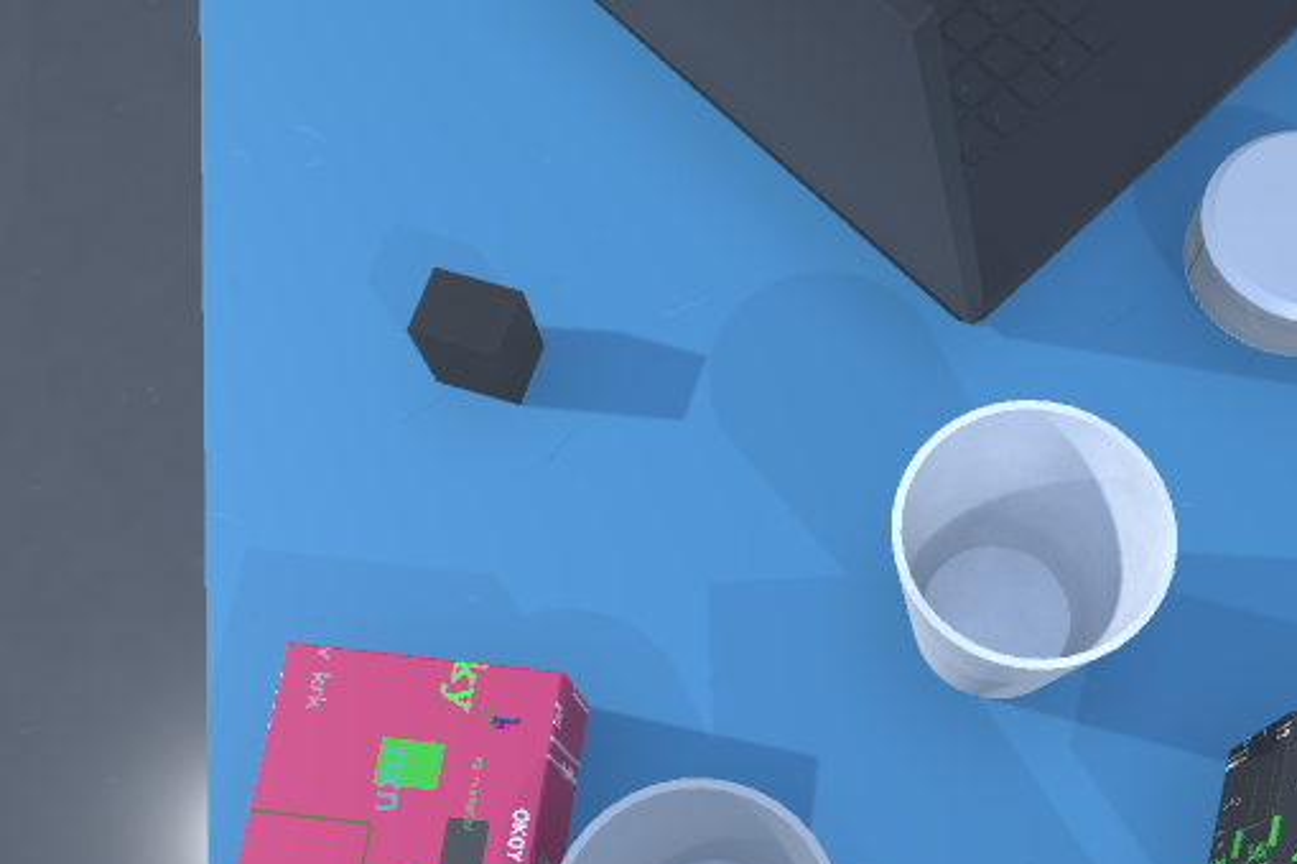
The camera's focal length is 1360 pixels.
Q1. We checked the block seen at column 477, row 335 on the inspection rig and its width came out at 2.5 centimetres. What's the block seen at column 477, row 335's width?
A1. 2.5 centimetres

